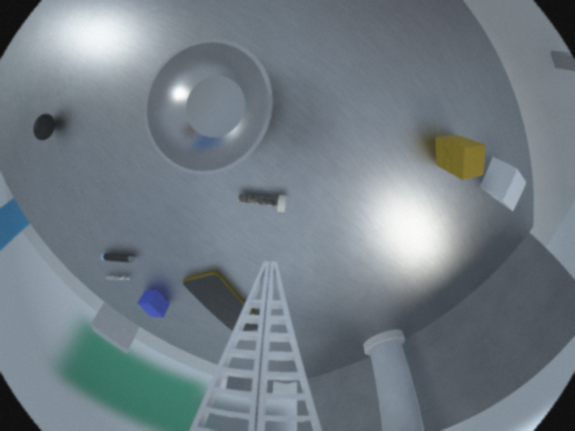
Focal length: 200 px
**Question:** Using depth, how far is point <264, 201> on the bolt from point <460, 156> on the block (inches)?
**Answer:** 7.1 inches

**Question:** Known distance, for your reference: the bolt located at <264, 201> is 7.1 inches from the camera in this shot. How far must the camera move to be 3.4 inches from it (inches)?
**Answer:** 3.7 inches

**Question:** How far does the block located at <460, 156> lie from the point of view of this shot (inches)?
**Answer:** 4.9 inches

